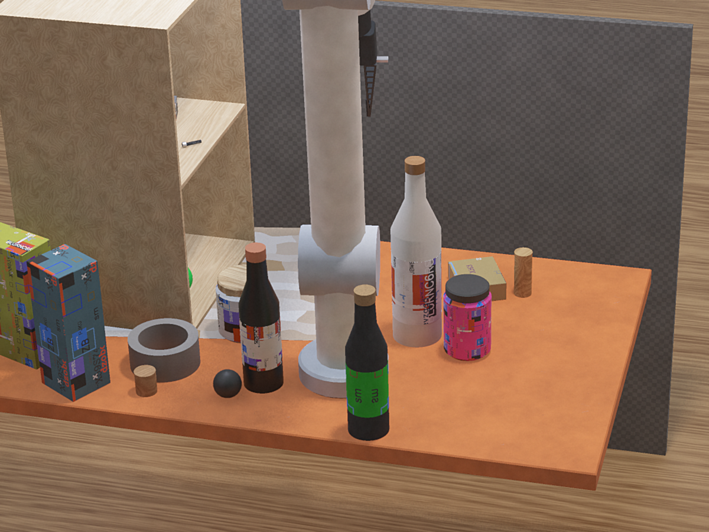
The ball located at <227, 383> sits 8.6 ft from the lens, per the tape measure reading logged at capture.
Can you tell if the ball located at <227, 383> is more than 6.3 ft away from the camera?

Yes

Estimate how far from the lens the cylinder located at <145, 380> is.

8.7 ft

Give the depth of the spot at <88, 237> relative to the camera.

9 ft

